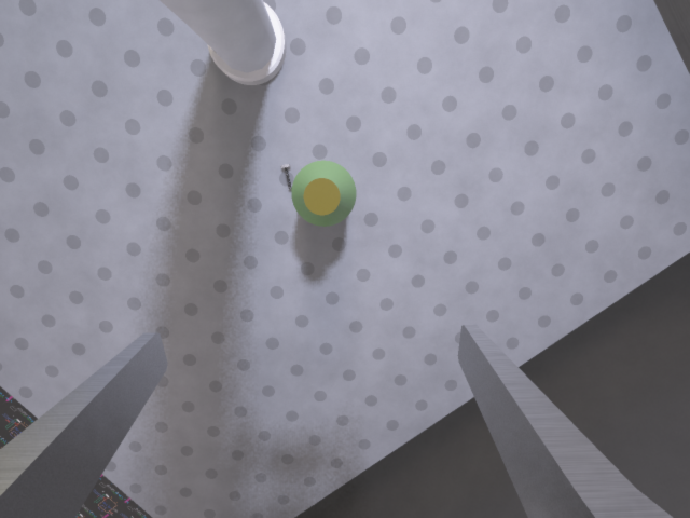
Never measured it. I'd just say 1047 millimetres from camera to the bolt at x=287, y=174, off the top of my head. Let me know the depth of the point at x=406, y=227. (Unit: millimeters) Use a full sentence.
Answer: Measured from the camera, the point at x=406, y=227 is 476 millimetres away.
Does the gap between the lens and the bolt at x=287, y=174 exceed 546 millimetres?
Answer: no
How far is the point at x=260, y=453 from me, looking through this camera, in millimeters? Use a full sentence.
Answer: Along the camera's viewing axis, the point at x=260, y=453 is 550 millimetres out.
